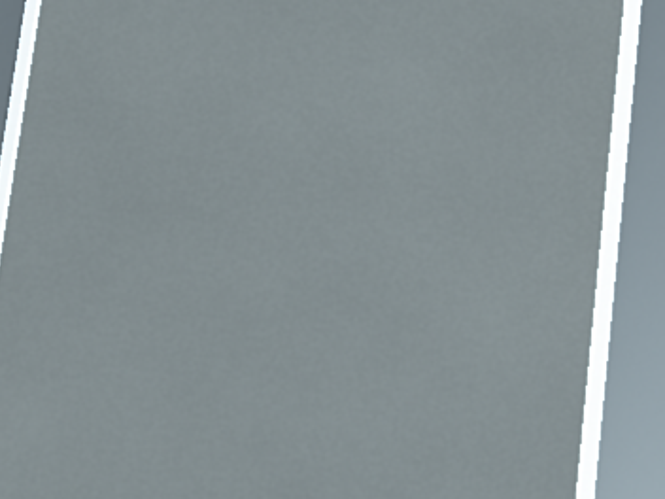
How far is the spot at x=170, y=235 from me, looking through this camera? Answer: 49.6 centimetres
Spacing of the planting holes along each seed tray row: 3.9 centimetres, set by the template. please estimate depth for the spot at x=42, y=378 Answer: 48.9 centimetres
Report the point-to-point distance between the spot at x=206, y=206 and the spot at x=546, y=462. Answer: 5.1 centimetres
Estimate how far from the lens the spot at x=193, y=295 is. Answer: 49.3 centimetres
